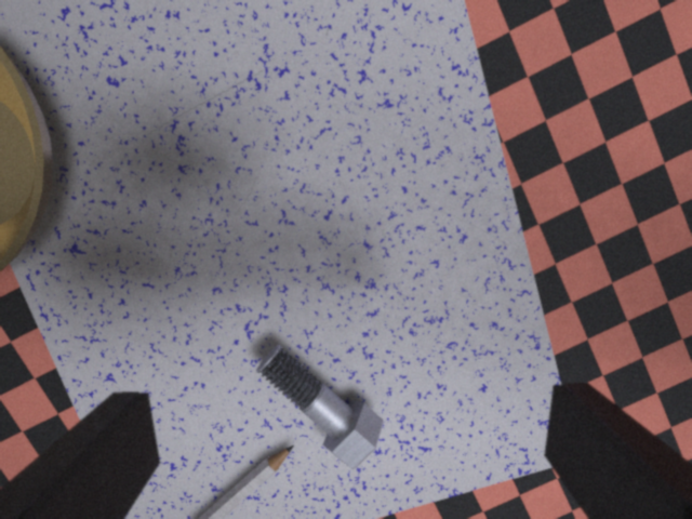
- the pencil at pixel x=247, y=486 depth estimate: 17.8 cm
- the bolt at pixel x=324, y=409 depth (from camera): 16.1 cm
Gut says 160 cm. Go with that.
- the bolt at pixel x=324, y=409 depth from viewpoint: 16.1 cm
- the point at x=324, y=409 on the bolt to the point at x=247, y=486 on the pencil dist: 6.2 cm
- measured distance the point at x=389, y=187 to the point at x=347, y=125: 3.4 cm
